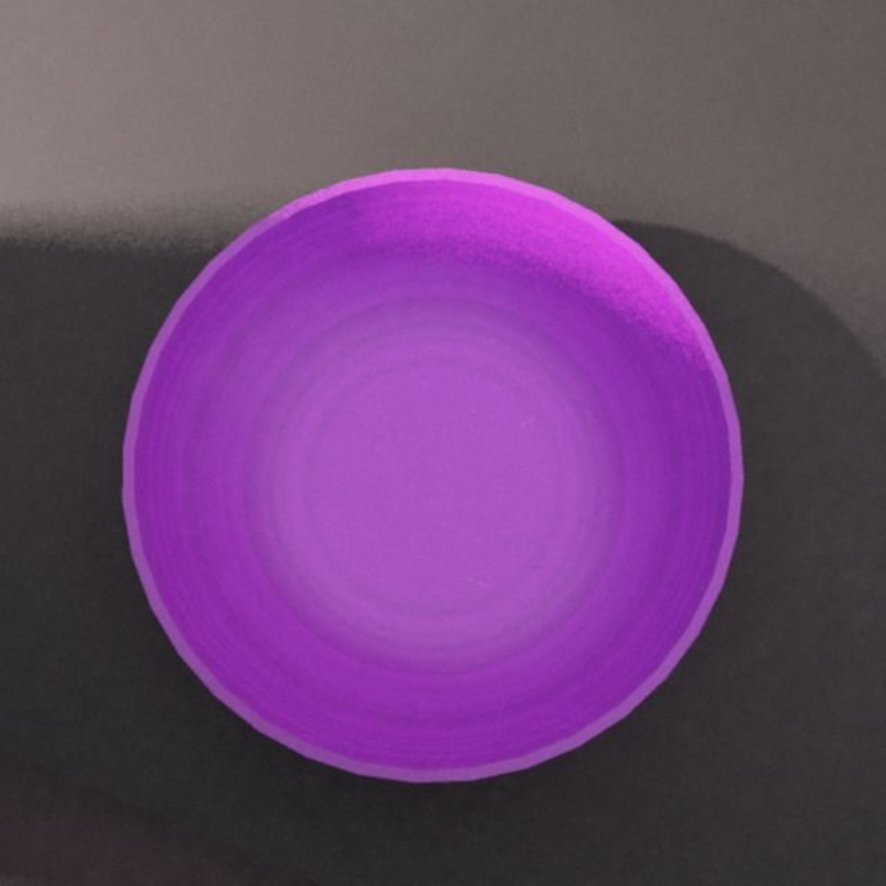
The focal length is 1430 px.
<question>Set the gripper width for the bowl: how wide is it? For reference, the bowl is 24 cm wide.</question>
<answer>24 cm</answer>
